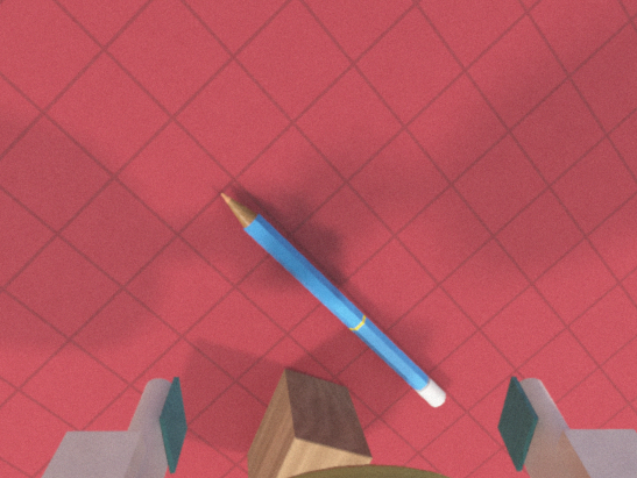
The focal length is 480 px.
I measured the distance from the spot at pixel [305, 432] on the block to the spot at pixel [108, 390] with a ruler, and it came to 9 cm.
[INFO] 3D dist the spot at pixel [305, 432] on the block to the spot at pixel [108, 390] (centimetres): 9
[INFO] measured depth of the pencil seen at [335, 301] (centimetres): 20
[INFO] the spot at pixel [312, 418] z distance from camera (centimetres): 18
